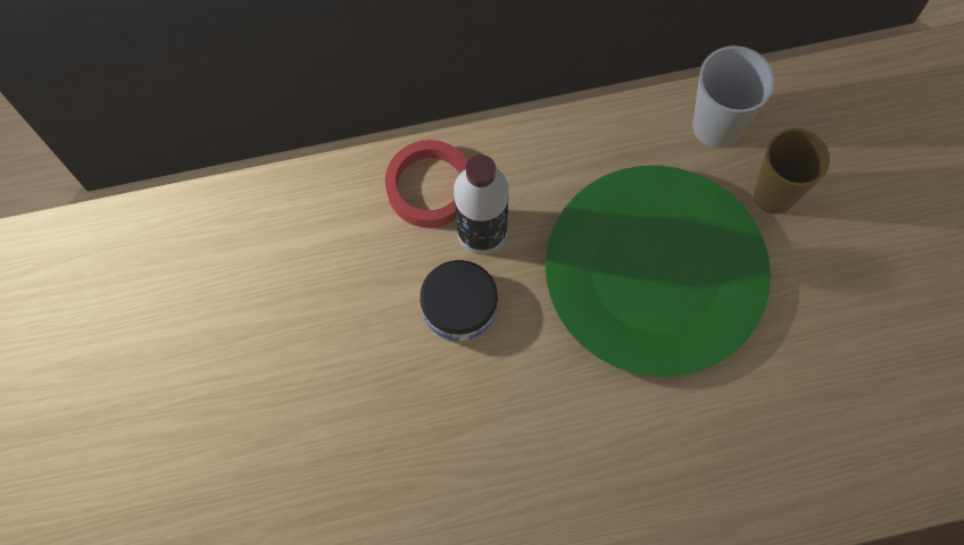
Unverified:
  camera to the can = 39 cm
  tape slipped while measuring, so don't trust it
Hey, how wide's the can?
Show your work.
Depth ≈ 119.1 cm
Edge pixels: (420, 300), (497, 300)
Span in the image = 497 - 420 = 77 px
Focal length ≈ 1100 px
Real span = depth * span in the image / focal length = 119.1 * 77 / 1100 = 8.3 cm
